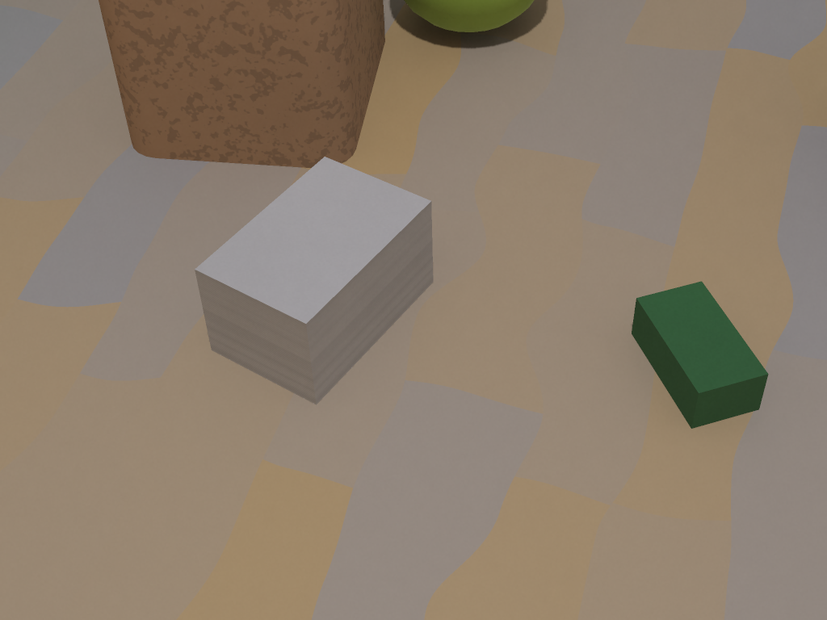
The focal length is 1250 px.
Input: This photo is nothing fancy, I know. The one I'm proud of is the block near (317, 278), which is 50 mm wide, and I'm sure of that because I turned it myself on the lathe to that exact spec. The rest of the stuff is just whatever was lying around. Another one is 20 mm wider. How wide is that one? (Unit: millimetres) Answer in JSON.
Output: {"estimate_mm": 70}
